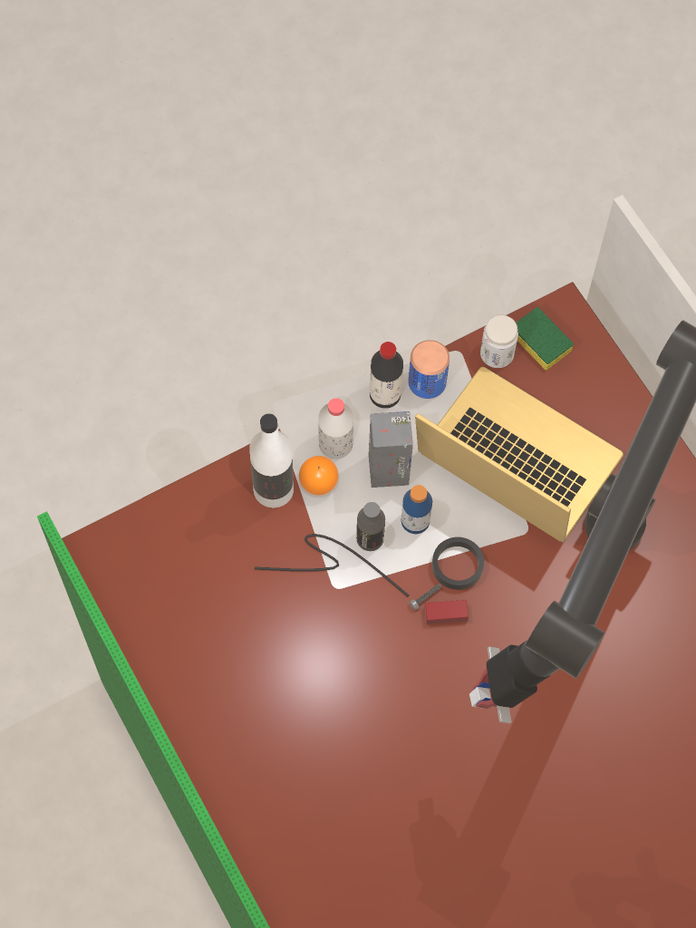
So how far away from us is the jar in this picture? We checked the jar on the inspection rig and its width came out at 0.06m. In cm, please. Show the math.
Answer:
True size: about 6.0 cm (given)
Opposite edges: (482, 338), (516, 344)
Size in pixels = sqrt((516 - 482)^2 + (344 - 338)^2) = 35 px
Focal length: about 1820 px
Depth = focal length * true size / size in pixels = 1820 * 6.0 / 35 = 312.0 cm
